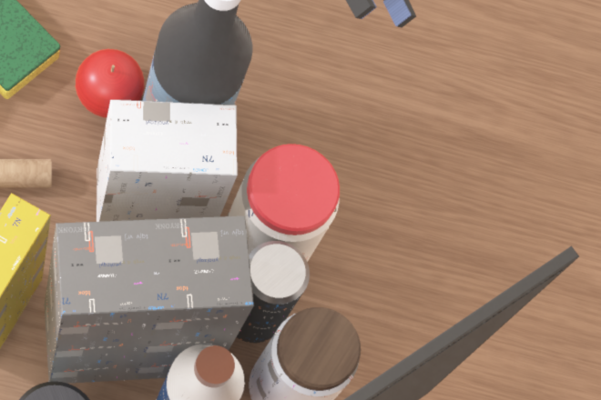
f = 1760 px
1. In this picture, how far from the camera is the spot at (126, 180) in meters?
1.4 meters.
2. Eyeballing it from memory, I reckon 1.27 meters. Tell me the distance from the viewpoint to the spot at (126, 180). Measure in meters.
1.4 meters.
